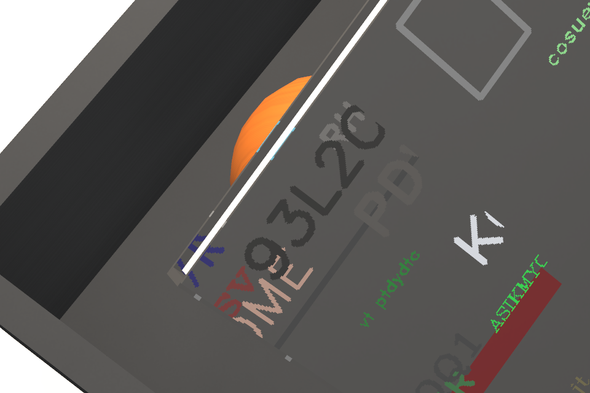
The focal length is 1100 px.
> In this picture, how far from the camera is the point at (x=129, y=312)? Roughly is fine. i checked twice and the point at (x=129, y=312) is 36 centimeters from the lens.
36 centimeters
